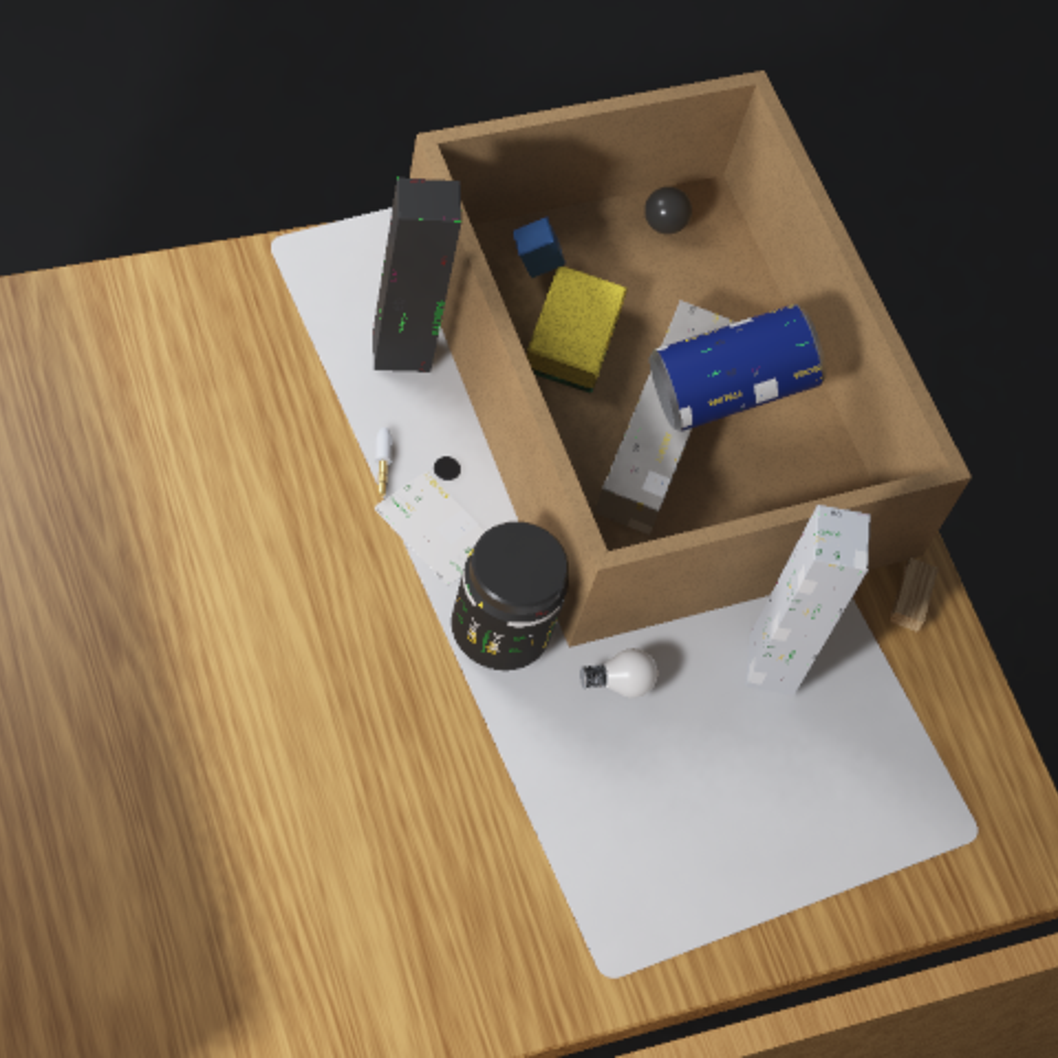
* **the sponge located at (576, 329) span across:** 0.06m
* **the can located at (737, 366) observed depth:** 1.67m
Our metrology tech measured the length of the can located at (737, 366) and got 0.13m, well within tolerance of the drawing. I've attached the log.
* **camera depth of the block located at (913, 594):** 1.74m
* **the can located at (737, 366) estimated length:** 0.13m
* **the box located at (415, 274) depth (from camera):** 1.68m
